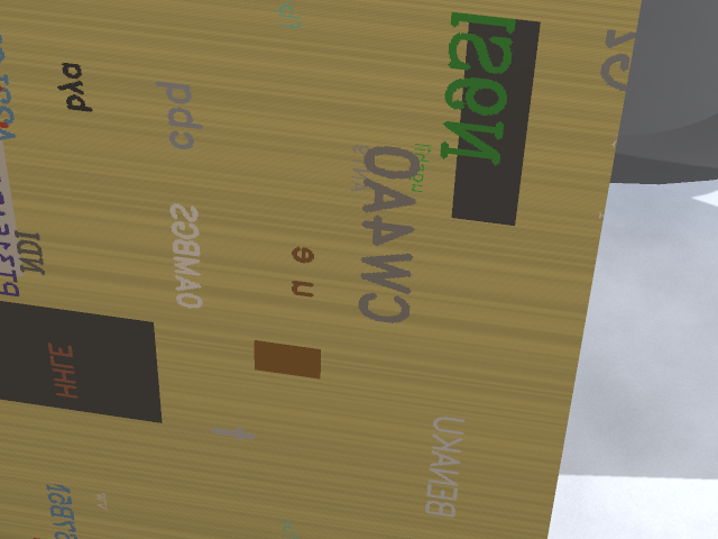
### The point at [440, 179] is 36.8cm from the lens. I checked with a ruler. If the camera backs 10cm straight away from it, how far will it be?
46.8cm.

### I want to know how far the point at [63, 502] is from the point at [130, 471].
About 3cm.

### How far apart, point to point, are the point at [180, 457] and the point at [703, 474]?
About 20.5cm.

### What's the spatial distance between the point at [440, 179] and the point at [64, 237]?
About 10.2cm.

